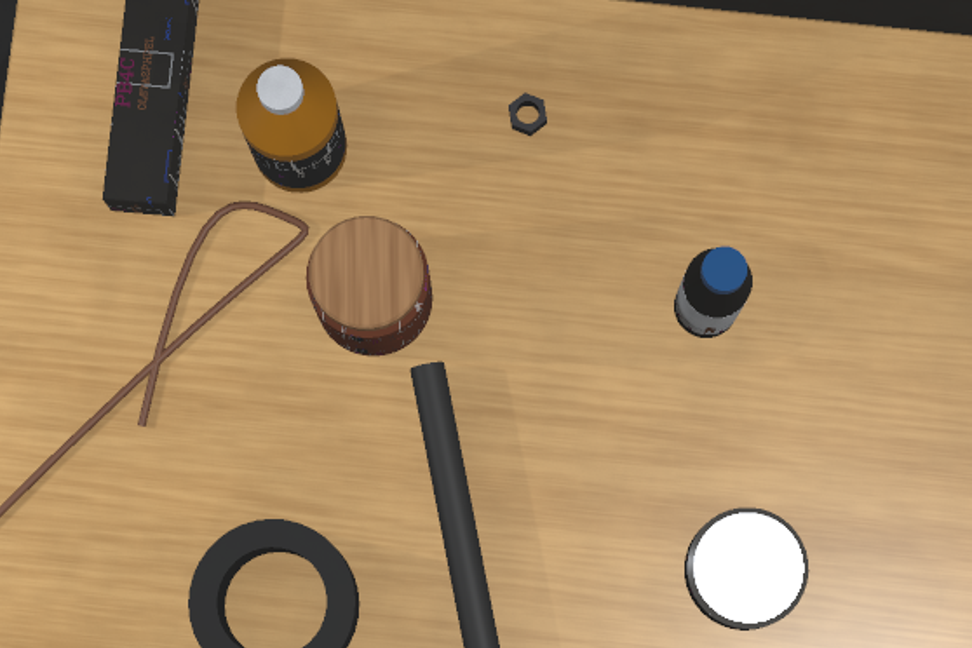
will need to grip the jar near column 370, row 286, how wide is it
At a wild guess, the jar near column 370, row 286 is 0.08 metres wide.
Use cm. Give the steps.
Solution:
Depth: about 157.2 cm
Edges: (307, 286), (431, 286)
Span in pixels = 431 - 307 = 124 px
Focal length: about 2310 px
Actual span = depth * span in pixels / focal length = 157.2 * 124 / 2310 = 8.4 cm
